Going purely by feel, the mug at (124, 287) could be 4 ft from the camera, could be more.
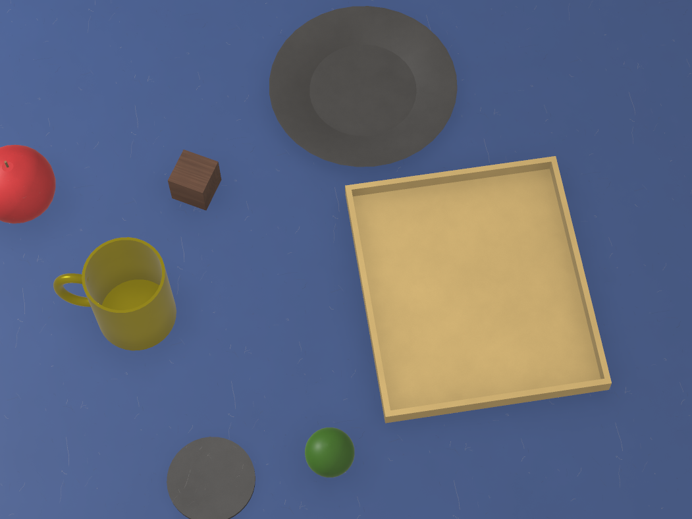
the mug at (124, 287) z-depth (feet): 5
